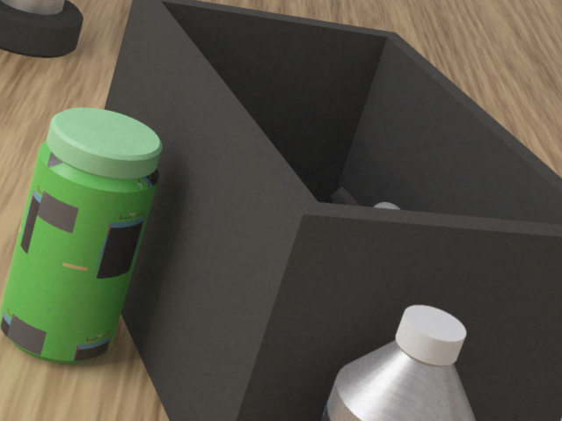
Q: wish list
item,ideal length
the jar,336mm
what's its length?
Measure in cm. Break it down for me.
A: Depth ≈ 74.1 cm
Edge pixels: (49, 361), (111, 111)
Size in pixels = √((111 − 49)² + (361 − 111)²) = 258 px
Focal length ≈ 1310 px
Actual size = depth × size in pixels / focal length = 74.1 × 258 / 1310 = 14.6 cm
